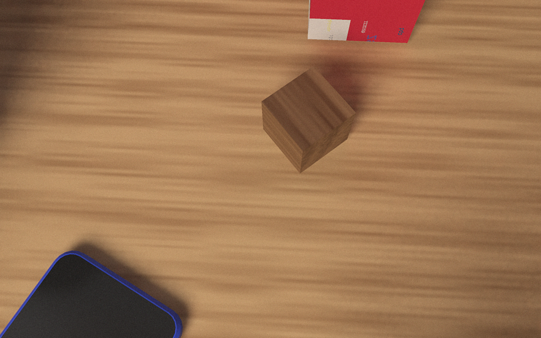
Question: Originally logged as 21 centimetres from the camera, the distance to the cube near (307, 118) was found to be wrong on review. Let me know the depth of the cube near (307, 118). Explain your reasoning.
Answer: True span ≈ 4.1 cm
Edges: (274, 142), (339, 94)
Span in pixels = sqrt((339 - 274)^2 + (142 - 94)^2) = 81 px
Focal length ≈ 510 px
Depth = focal length * true span / span in pixels = 510 * 4.1 / 81 = 25.8 cm
